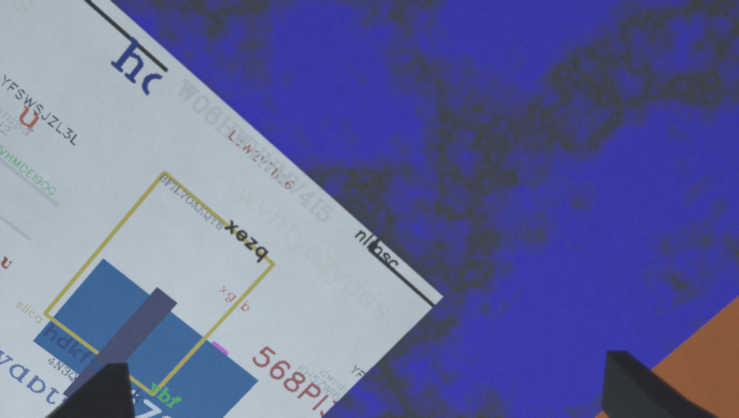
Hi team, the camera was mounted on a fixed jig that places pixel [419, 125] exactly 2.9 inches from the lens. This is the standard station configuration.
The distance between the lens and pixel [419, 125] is 2.9 inches.
